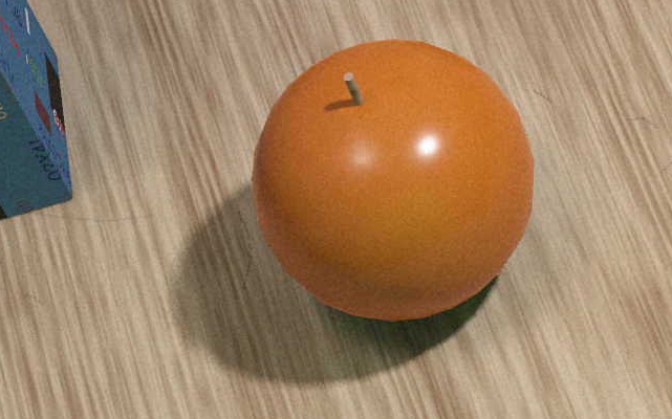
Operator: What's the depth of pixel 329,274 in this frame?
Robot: approximately 80.7 cm
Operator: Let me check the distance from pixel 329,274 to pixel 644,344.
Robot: approximately 8.2 cm
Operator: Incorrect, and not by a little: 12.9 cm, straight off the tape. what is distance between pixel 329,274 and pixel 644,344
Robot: 12.9 cm
